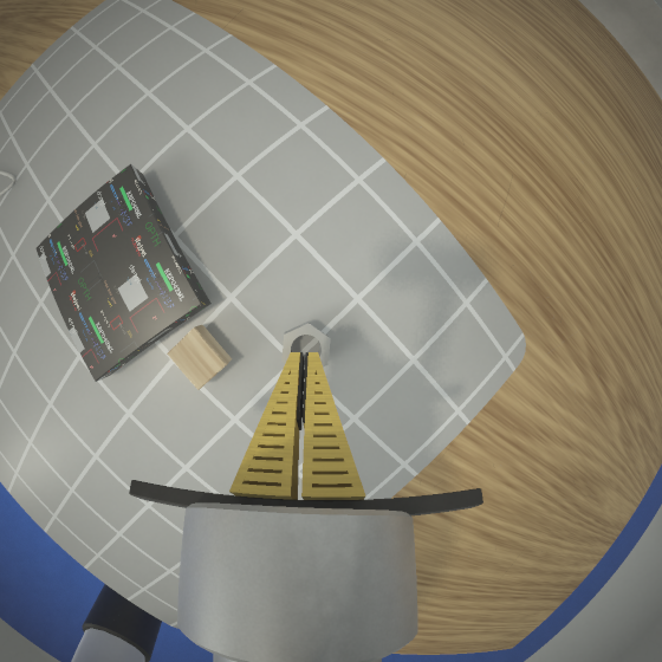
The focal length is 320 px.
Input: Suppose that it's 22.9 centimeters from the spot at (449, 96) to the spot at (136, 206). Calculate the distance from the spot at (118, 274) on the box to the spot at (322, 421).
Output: It comes to 13.9 centimeters.
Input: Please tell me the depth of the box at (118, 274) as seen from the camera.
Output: It's 14.9 centimeters away.
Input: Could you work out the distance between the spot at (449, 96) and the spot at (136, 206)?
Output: The answer is 22.9 centimeters.
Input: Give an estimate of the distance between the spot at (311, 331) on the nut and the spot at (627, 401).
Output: I get 35.7 centimeters.
